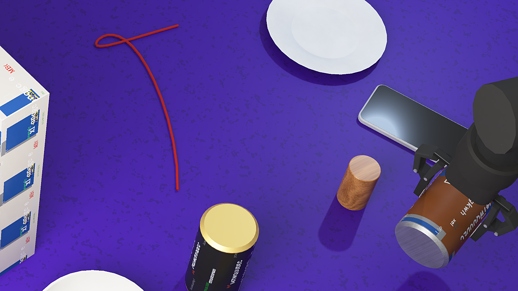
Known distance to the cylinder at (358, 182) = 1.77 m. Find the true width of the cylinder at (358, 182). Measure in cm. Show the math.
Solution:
Depth ≈ 177.0 cm, as given
Endpoints: (343, 176), (373, 189)
Size in pixels = √((373 - 343)² + (189 - 176)²) = 33 px
Focal length ≈ 1230 px
Physical size = depth · size in pixels / focal length = 177.0 · 33 / 1230 = 4.7 cm
